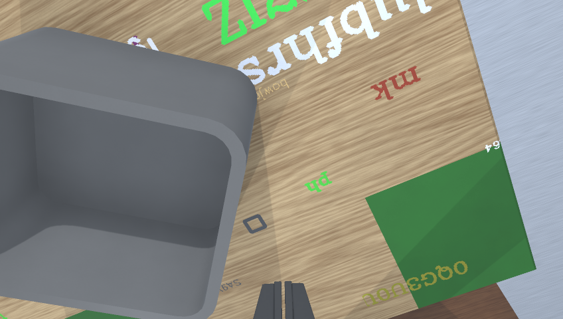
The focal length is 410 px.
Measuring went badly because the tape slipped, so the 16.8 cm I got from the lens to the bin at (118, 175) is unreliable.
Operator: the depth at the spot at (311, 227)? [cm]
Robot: 30.9 cm.
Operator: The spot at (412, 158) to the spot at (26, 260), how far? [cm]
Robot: 25.2 cm.
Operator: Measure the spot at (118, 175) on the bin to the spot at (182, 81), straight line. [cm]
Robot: 11 cm.
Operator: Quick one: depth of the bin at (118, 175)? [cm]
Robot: 28.5 cm.
